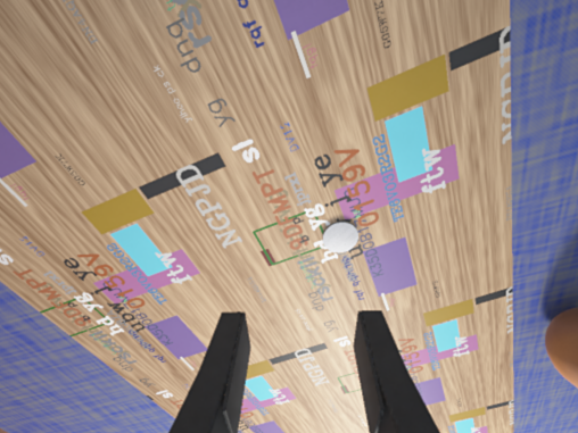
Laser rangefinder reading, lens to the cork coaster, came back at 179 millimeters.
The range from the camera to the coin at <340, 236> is 183 millimeters.
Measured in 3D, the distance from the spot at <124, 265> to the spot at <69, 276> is 40 millimeters.
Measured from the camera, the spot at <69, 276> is 197 millimeters away.
